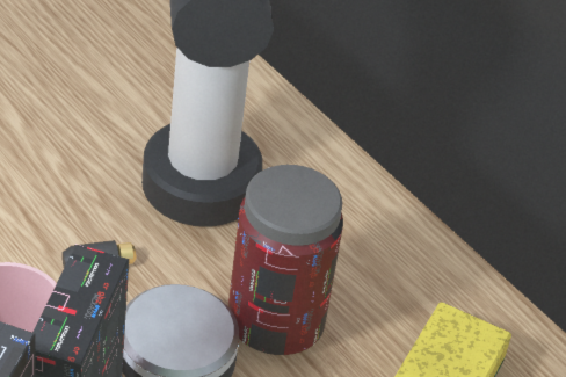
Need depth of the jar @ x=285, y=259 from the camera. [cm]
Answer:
around 111.7 centimetres
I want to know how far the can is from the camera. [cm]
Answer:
around 115.2 centimetres
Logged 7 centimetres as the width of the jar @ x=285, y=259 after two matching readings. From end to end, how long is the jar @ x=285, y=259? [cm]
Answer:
around 14.1 centimetres
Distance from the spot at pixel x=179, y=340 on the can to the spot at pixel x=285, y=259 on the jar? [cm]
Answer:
around 9.9 centimetres
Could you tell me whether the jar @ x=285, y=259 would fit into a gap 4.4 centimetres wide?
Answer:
no
